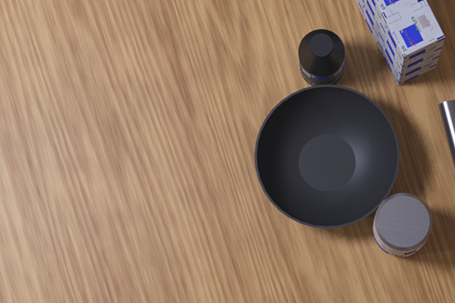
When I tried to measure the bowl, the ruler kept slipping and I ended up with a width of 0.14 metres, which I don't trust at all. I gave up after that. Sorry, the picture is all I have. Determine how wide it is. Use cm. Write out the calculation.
Depth ≈ 233.1 cm
Opposite edges: (276, 105), (377, 207)
Size in pixels = √((377 - 276)² + (207 - 105)²) = 144 px
Focal length ≈ 1780 px
Physical size = depth × size in pixels / focal length = 233.1 × 144 / 1780 = 18.9 cm
